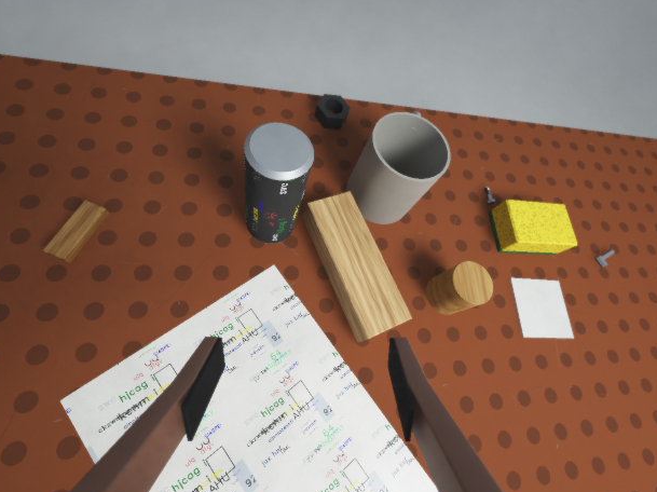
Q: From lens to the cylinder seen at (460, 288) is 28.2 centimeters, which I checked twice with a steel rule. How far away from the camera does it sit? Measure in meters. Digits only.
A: 0.282
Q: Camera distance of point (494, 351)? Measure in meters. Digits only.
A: 0.321
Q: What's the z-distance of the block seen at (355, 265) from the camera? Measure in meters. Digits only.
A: 0.287
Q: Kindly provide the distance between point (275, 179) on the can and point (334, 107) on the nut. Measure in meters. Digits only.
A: 0.214
